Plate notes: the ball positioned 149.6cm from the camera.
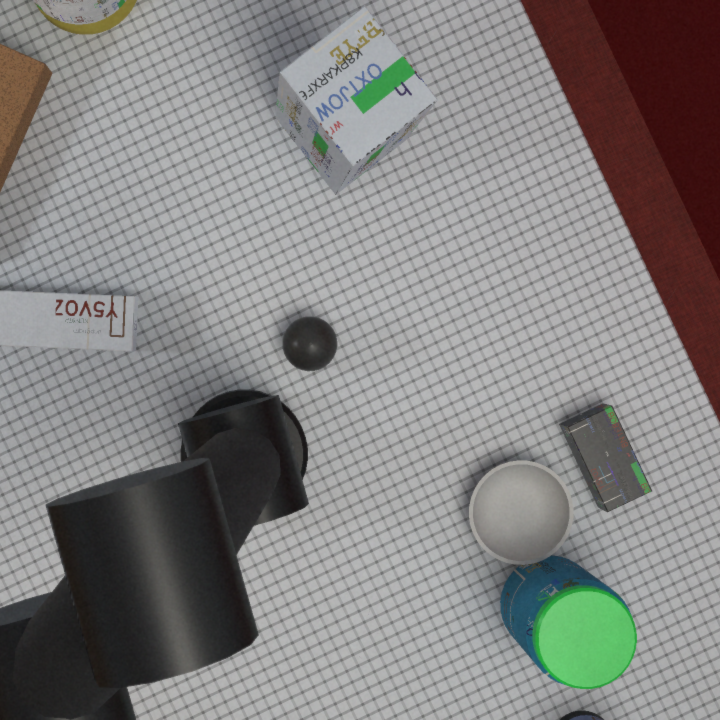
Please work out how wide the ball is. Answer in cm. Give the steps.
Distance from the camera = 149.6 cm (given)
Edges: (282, 343), (336, 343)
Apparent size = 336 − 282 = 54 px
Focal length ≈ 1490 px
Real size = distance from the camera × apparent size ÷ focal length = 149.6 × 54 ÷ 1490 = 5.4 cm
